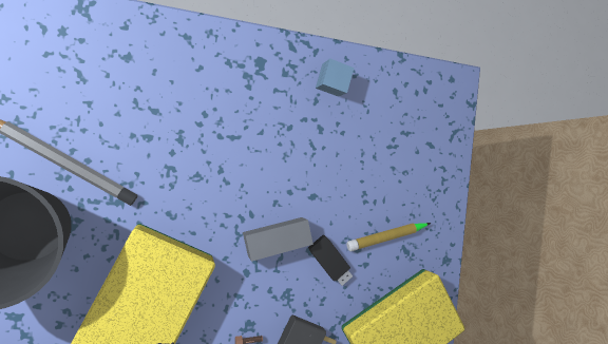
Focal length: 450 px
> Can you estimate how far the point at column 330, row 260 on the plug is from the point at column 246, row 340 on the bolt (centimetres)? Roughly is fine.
11
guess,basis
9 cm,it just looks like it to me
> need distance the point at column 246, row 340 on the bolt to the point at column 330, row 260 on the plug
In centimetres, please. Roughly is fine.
11
